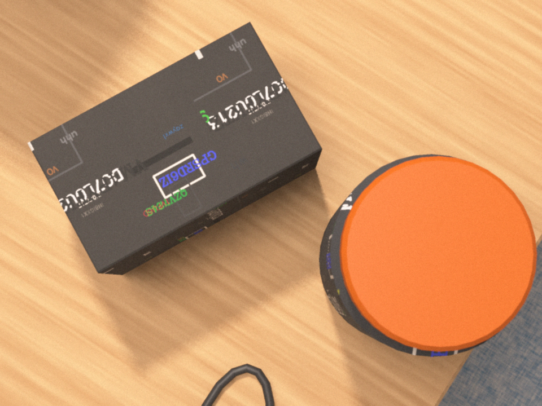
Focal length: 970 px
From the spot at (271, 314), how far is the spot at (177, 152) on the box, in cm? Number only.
11.2
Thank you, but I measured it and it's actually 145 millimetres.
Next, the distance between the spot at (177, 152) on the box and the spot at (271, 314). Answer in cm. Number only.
14.5
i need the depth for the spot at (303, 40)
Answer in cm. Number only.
66.6
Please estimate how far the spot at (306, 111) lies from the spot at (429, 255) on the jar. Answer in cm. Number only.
20.1
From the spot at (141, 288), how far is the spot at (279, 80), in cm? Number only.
17.9
